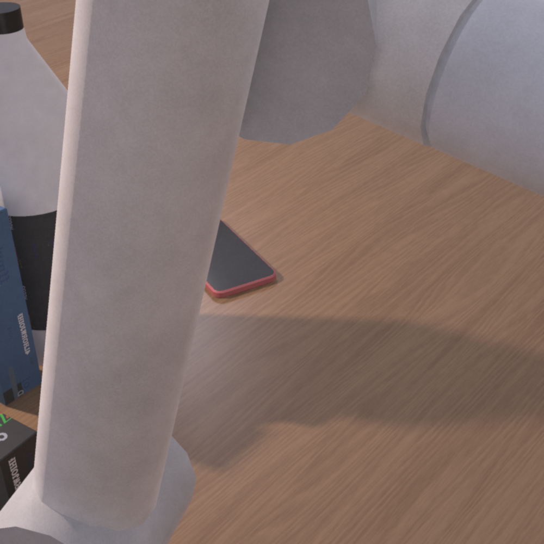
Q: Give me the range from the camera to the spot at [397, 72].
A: approx. 29.9 centimeters
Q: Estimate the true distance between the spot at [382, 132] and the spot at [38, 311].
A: approx. 61.5 centimeters
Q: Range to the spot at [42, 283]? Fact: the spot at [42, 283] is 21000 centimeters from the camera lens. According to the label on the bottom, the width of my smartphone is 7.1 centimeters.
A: About 76 centimeters, going by the photo. Is 21000 centimeters a typo?
